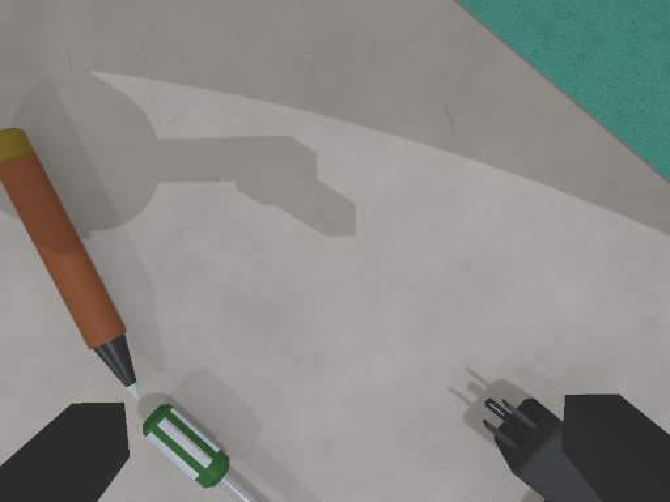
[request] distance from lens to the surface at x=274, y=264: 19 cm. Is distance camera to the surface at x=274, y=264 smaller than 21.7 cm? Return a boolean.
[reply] true
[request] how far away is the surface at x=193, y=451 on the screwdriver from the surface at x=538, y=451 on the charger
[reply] 12.8 cm
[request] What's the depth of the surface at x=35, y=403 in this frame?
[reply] 20.2 cm
